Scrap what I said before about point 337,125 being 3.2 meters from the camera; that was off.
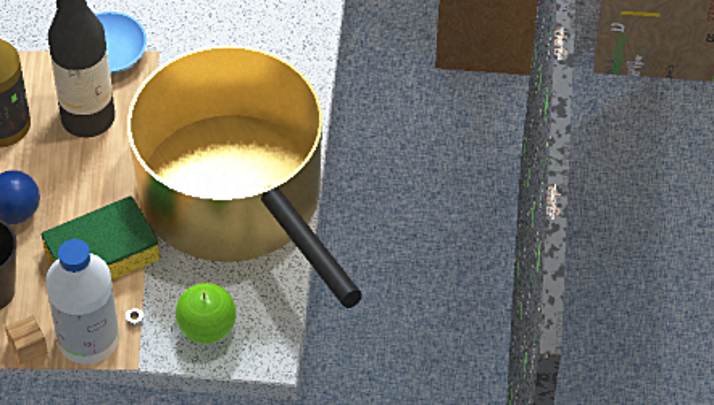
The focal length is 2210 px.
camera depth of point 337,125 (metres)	3.4
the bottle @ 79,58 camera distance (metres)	2.3
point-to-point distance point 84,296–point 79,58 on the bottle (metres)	0.3
